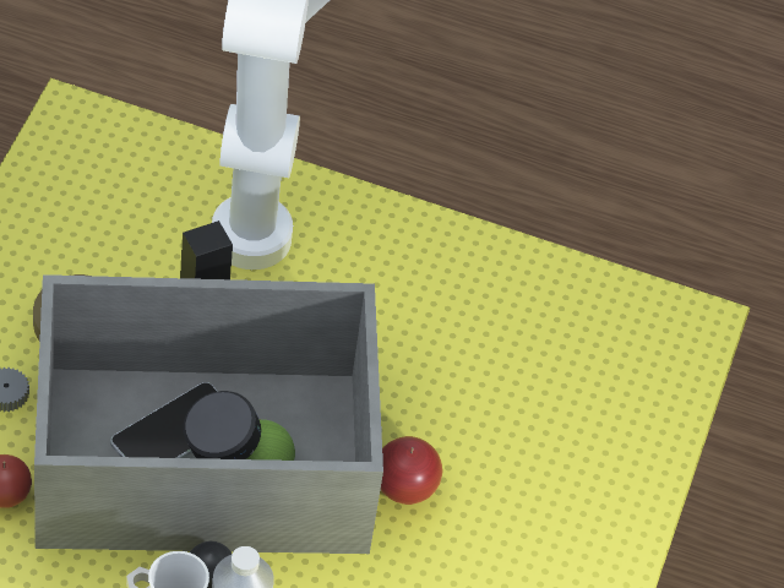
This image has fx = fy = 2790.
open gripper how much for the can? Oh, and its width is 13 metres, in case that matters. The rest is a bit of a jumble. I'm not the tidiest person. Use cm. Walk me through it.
13 metres can't be right, so I'll go by the picture.
Depth ≈ 315.4 cm
Endpoints: (184, 425), (260, 425)
Size in pixels = 260 - 184 = 76 px
Real size = depth · size in pixels / focal length = 315.4 · 76 / 2790 = 8.6 cm
